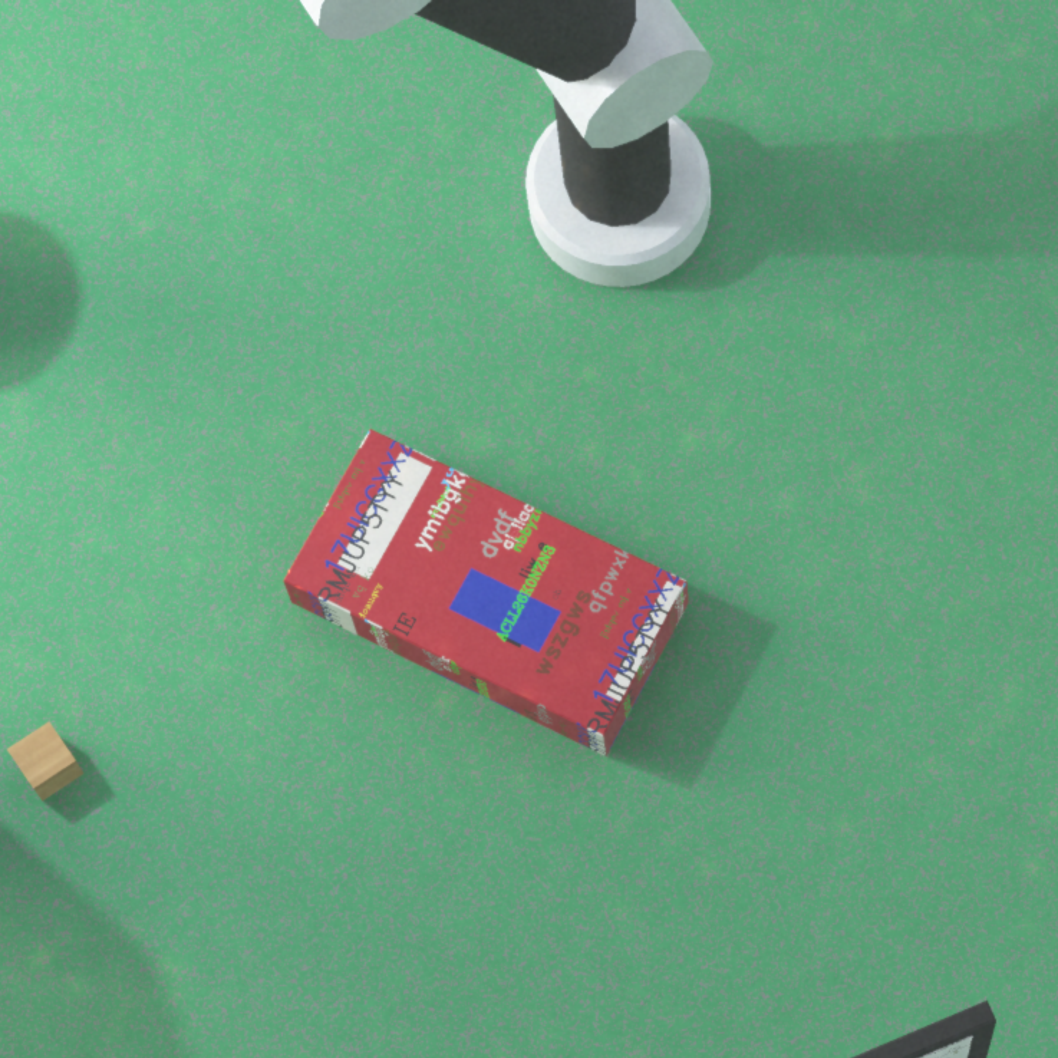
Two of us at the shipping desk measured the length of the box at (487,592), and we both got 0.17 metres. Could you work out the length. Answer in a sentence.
The span of the box at (487,592) along its longest direction is 0.17 metres.
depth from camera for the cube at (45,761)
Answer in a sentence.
The cube at (45,761) is at a depth of 1.8 metres.
